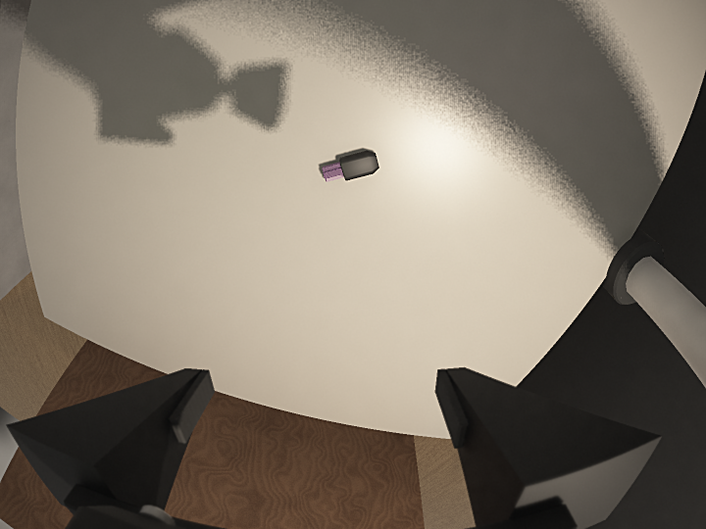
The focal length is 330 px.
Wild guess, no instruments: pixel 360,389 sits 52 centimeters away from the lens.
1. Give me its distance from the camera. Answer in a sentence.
It's about 39.8 centimeters away.
